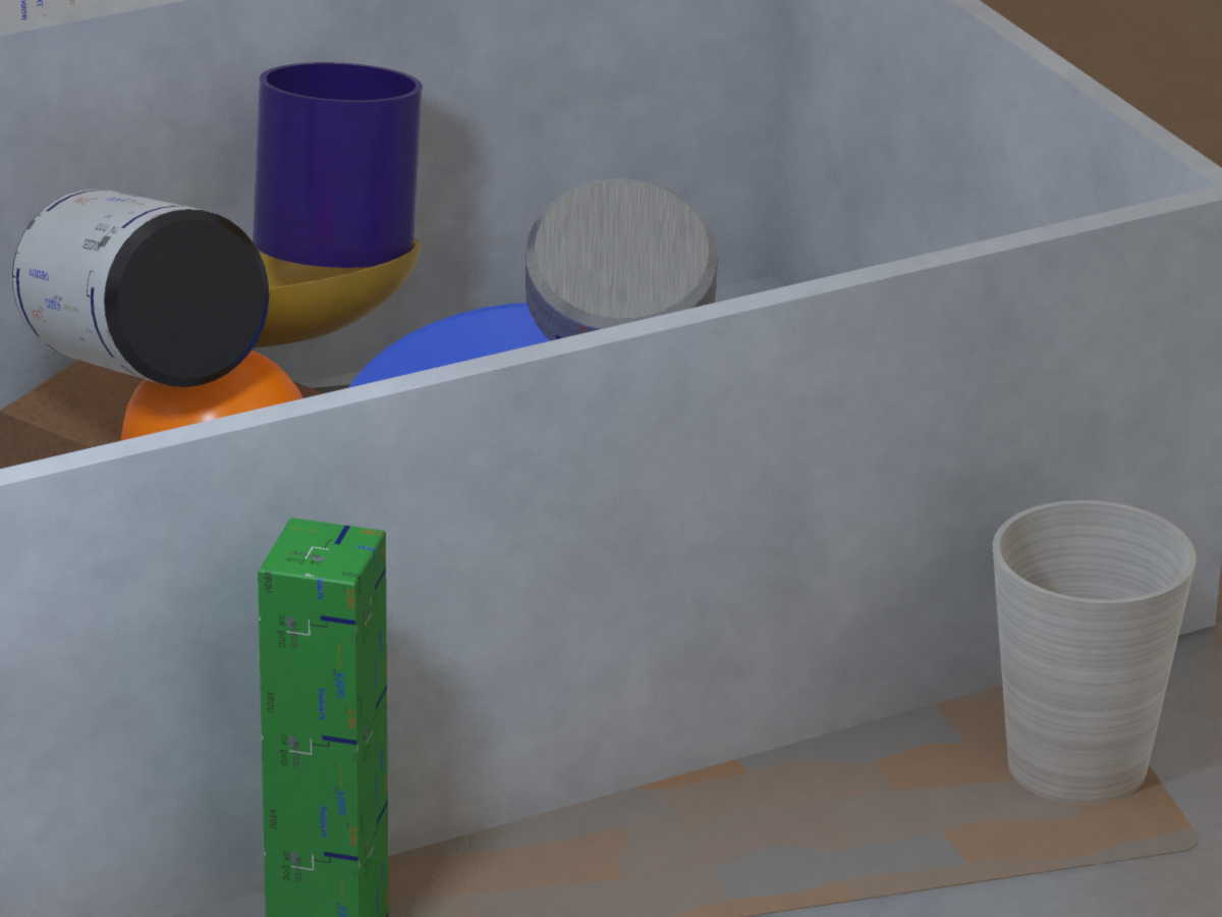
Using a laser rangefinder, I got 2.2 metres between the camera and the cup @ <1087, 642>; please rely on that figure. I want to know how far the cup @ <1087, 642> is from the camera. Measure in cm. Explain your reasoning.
Distance from the camera ≈ 220.0 cm (as stated)
Answer: 220.0 cm
